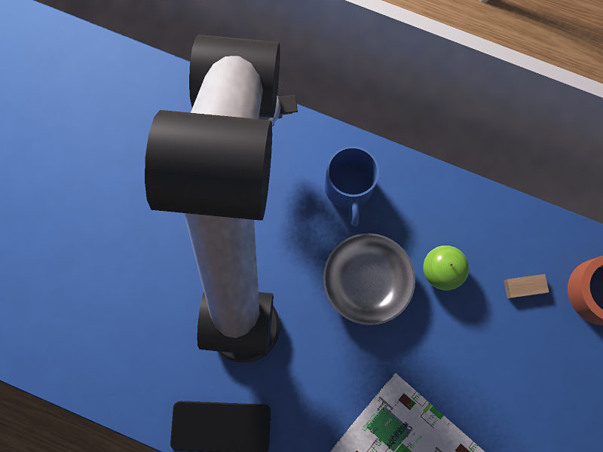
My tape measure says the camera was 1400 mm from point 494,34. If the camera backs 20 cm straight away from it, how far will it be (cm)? 160 cm
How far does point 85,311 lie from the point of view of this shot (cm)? 76.2 cm
